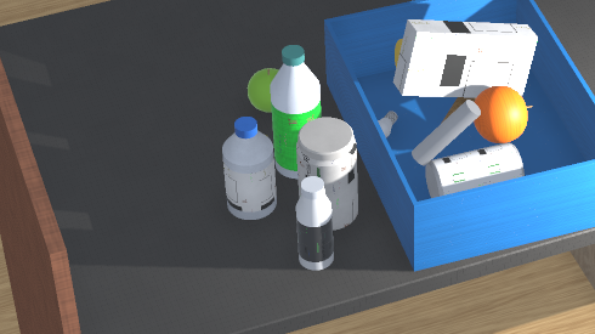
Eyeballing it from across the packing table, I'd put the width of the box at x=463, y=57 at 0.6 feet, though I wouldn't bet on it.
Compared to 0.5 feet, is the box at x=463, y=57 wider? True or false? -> False.
